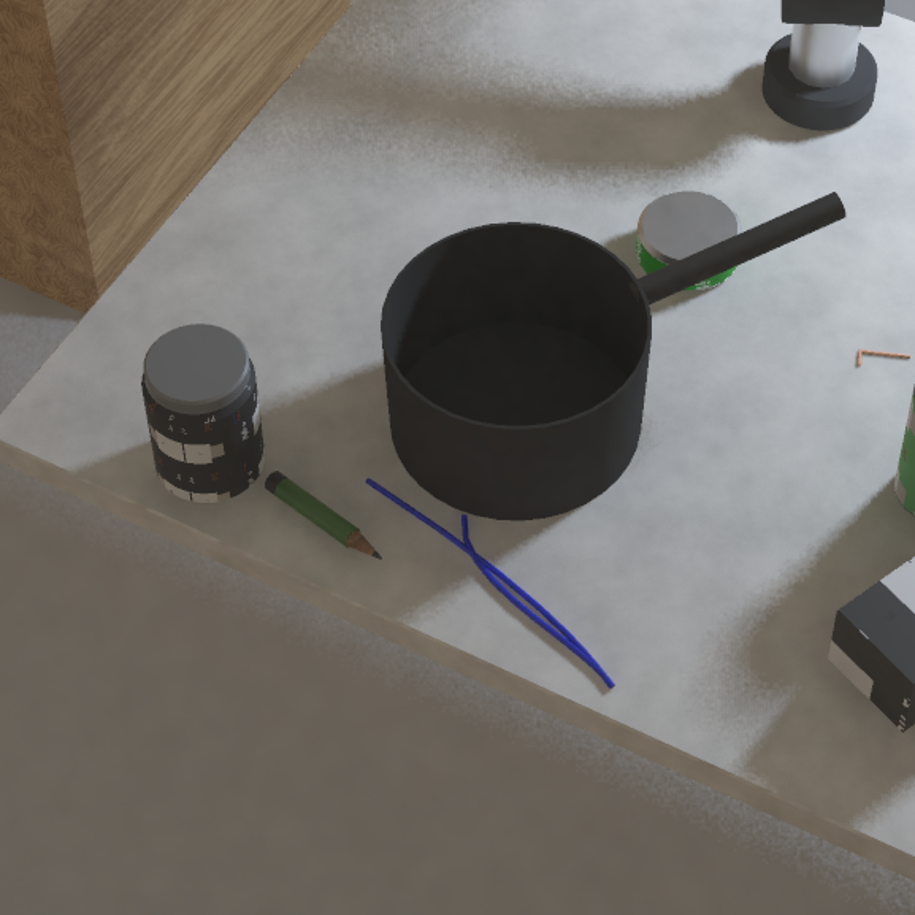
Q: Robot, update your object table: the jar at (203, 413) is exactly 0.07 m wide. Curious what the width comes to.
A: 0.07 m wide.
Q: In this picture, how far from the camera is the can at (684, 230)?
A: 1.76 m.
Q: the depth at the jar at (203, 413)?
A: 1.56 m.
